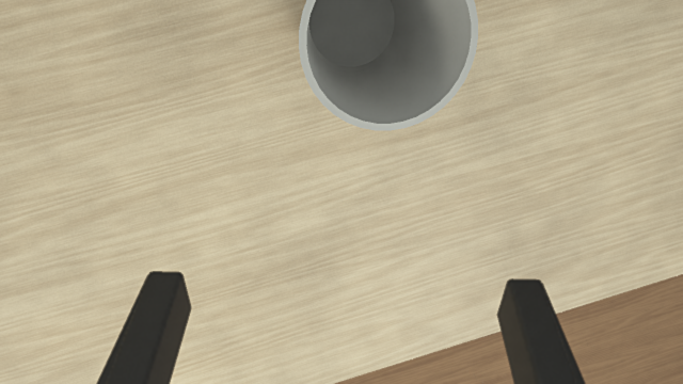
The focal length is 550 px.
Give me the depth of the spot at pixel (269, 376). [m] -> 0.354 metres
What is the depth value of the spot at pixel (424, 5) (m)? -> 0.243 metres
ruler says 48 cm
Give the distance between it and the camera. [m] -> 0.48 metres
